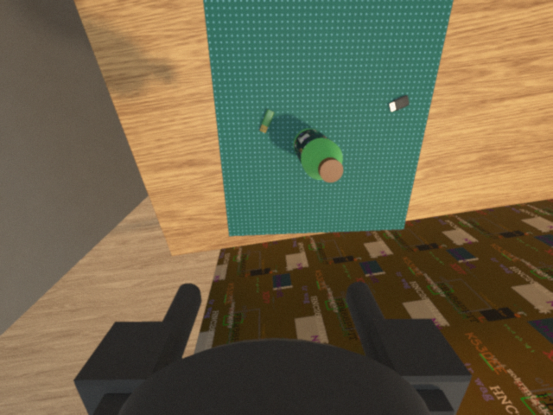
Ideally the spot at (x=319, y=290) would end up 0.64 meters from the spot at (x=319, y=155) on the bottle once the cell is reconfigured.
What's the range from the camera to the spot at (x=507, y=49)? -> 0.438 meters
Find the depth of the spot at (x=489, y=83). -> 0.458 meters
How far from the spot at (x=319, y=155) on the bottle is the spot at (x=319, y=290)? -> 0.532 meters
